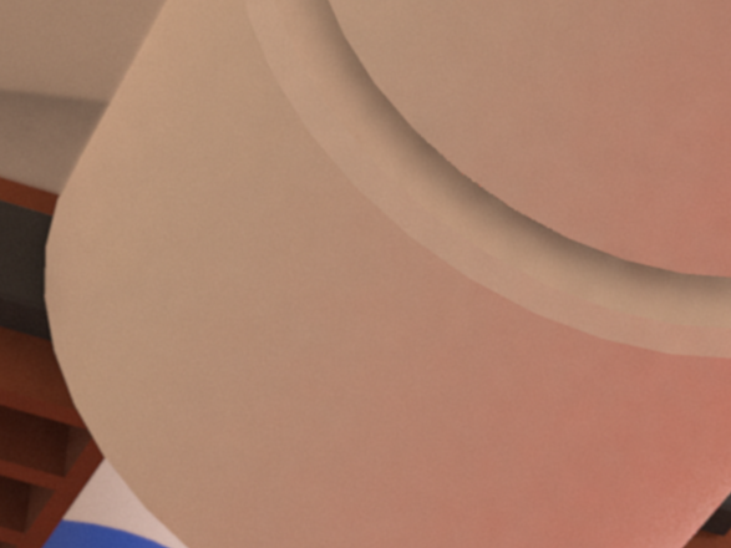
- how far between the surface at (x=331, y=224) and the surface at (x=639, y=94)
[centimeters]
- 3.7 cm
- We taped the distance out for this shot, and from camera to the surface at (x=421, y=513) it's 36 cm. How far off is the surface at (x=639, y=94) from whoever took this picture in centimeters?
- 32.1 cm
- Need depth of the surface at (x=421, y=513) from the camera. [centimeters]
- 36 cm
